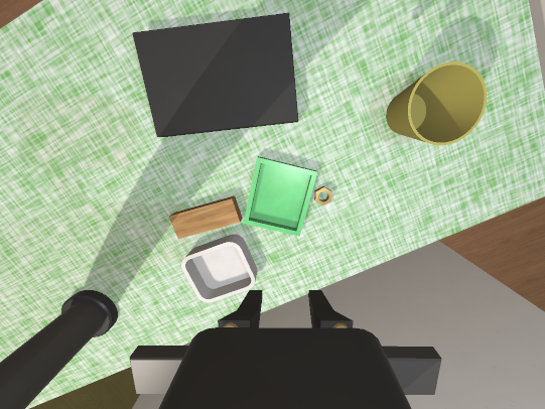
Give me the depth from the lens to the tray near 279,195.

I'd say 40.7 cm.

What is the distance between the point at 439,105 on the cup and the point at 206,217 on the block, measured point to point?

It comes to 37 cm.

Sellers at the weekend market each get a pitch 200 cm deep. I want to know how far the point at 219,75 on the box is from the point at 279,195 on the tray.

They're about 18.8 cm apart.

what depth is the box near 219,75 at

Close to 34.4 cm.

